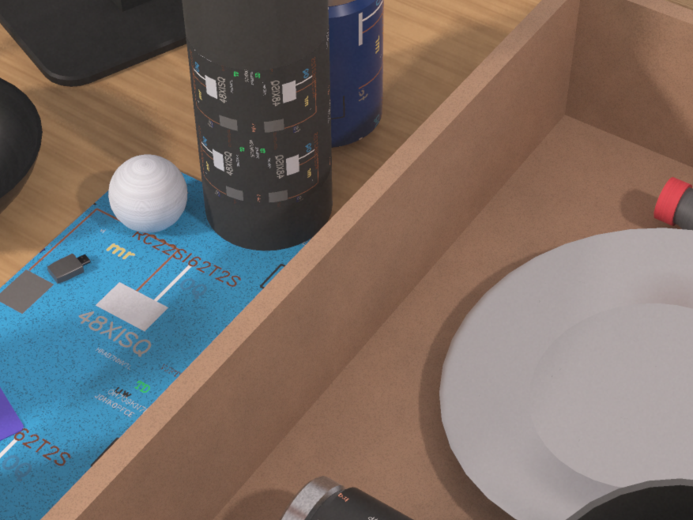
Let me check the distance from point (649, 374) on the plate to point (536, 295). roughly 9.2 centimetres
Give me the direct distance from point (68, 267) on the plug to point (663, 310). roughly 38.3 centimetres
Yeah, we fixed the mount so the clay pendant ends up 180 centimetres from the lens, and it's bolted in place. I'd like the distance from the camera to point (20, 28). roughly 113.1 centimetres
